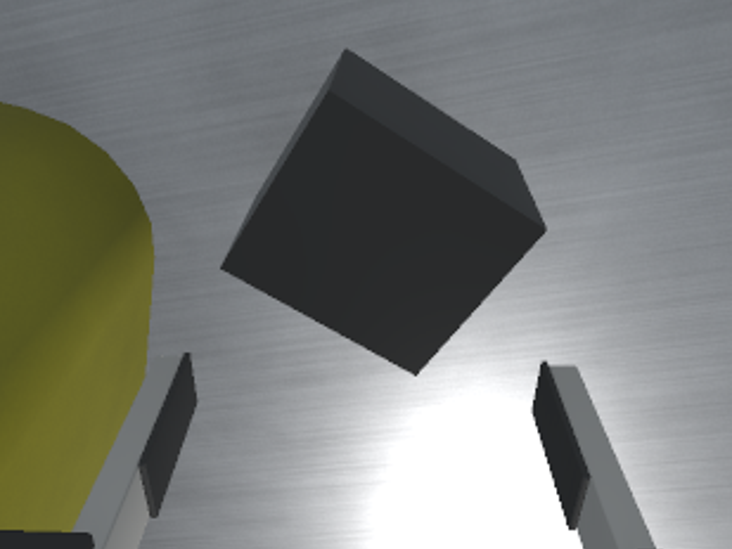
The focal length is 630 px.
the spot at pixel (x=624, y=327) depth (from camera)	17.9 centimeters
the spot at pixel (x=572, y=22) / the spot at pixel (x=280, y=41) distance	6.6 centimeters
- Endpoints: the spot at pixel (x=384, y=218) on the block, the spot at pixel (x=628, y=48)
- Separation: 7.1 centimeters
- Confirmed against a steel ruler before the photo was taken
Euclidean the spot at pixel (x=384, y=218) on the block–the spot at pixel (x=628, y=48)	7.1 centimeters
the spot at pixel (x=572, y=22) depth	13.9 centimeters
